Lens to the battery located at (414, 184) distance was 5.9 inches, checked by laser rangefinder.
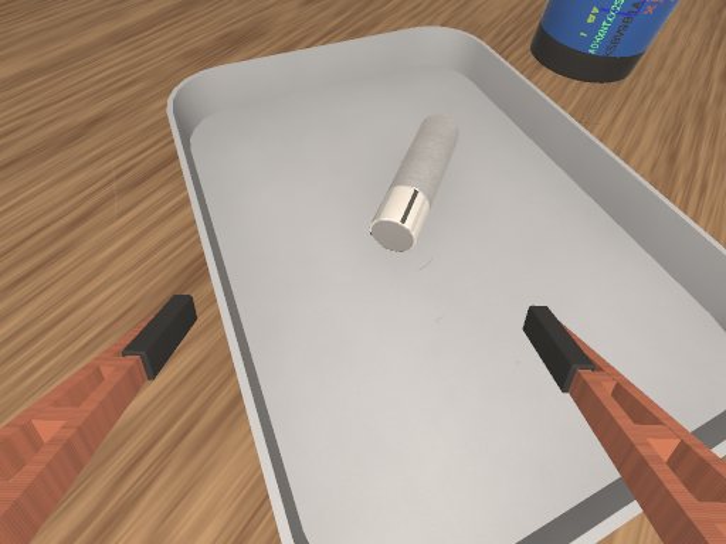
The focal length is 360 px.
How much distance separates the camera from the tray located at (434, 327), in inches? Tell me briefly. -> 5.5 inches from the camera.
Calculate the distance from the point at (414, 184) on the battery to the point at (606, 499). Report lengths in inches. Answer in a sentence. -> It comes to 4.8 inches.
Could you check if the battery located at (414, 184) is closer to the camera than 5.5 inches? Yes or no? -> No
